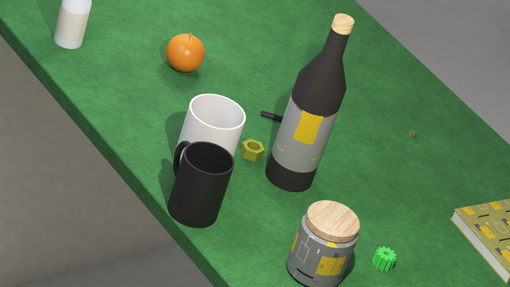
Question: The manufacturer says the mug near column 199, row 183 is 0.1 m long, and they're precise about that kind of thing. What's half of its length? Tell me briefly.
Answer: It works out to 0.05 m.

